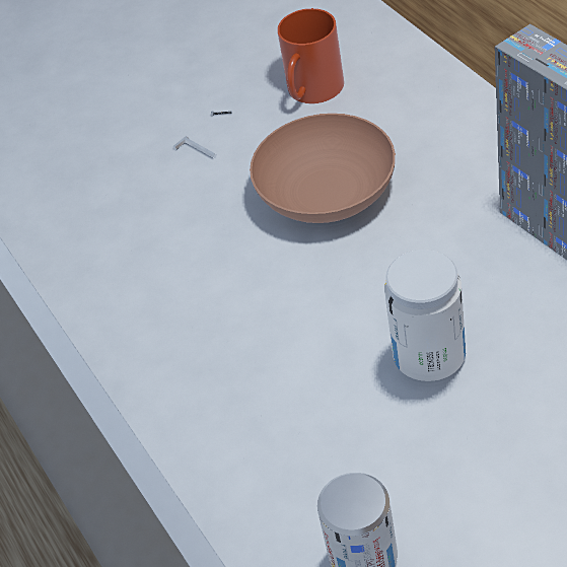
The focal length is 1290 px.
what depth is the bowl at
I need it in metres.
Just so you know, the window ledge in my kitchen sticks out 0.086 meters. 1.81 meters
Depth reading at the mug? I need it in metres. 1.85 meters
